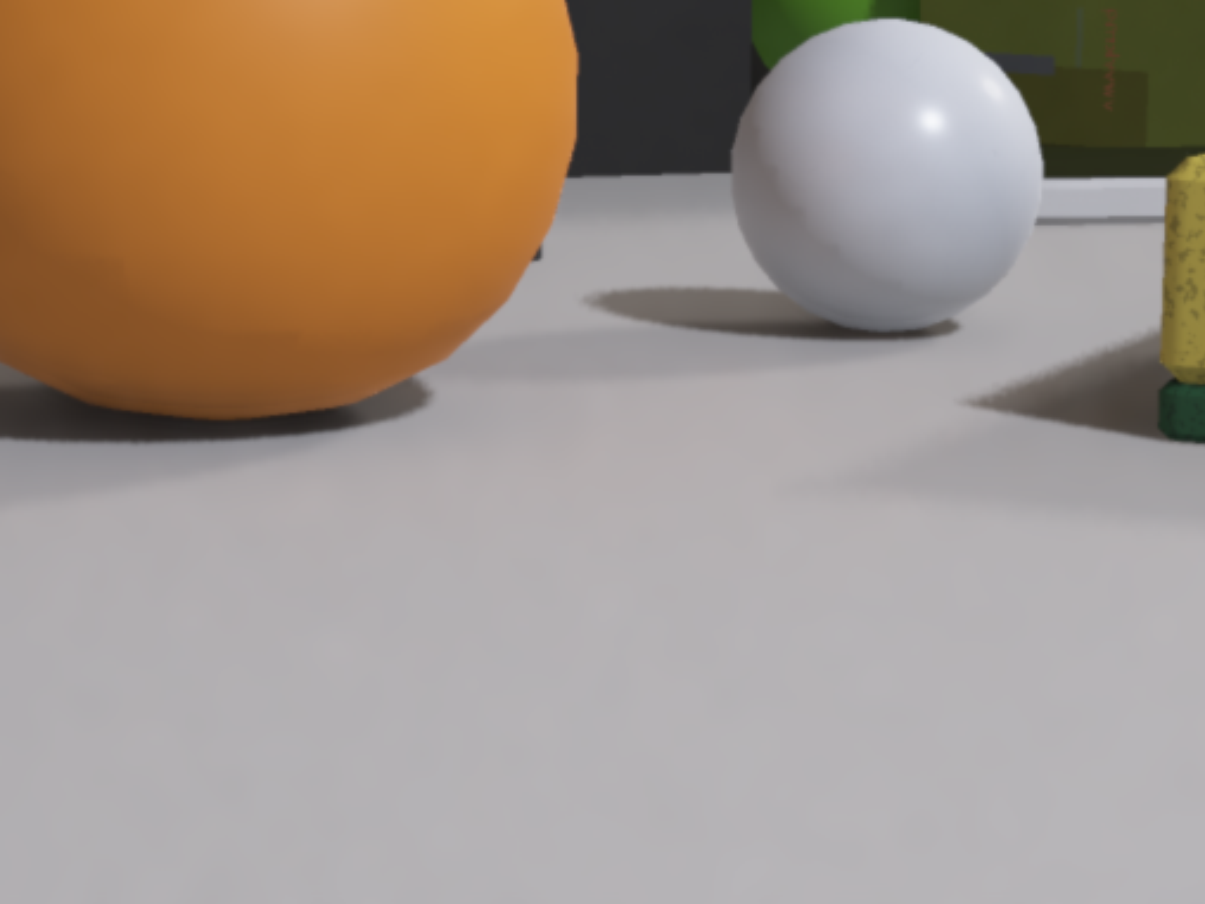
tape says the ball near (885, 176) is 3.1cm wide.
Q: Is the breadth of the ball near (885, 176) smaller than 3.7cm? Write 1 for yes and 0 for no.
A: 1
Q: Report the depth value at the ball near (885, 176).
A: approximately 31.2cm
